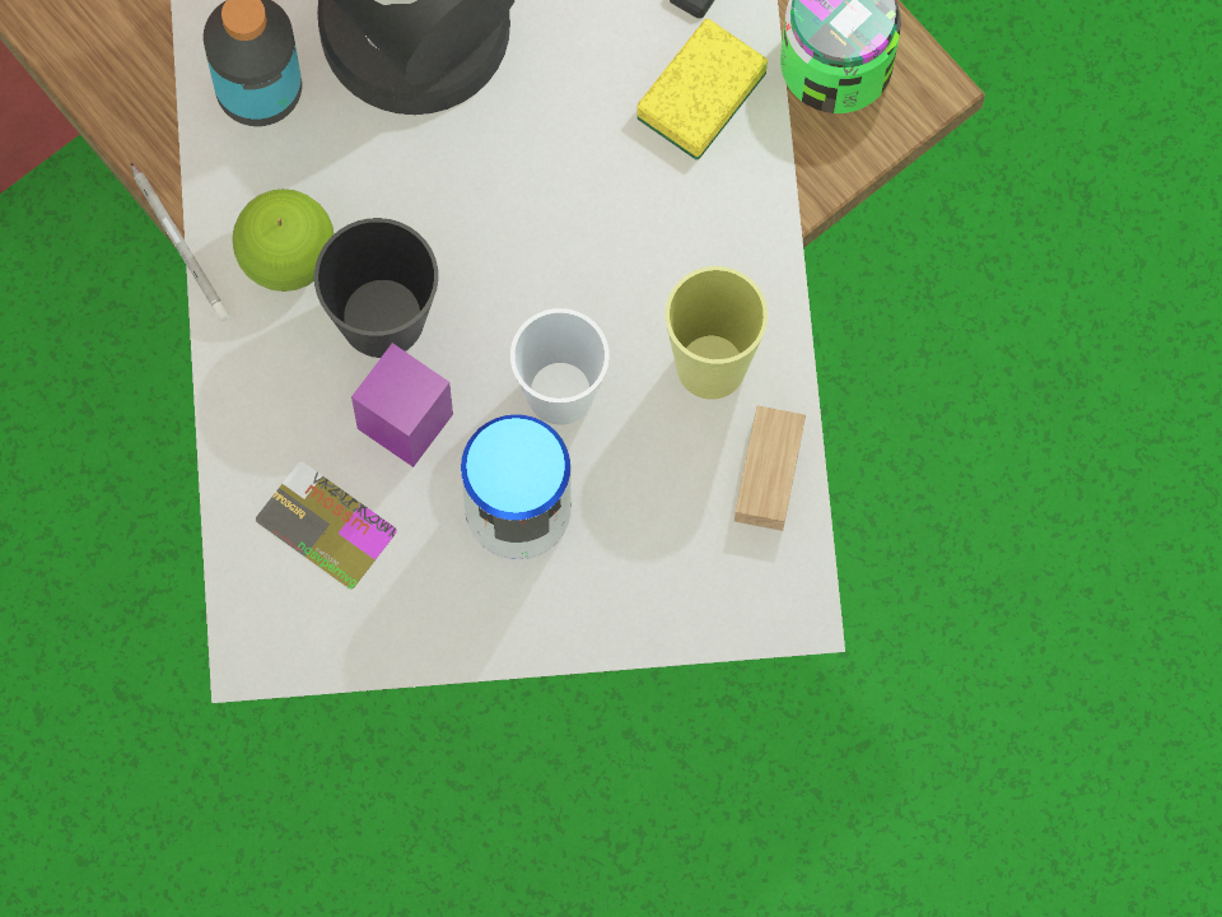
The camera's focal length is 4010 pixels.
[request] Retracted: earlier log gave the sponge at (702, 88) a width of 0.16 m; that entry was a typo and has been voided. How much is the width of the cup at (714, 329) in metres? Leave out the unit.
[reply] 0.07
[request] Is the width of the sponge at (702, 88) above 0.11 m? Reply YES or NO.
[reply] NO
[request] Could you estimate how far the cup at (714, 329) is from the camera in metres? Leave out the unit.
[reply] 2.83
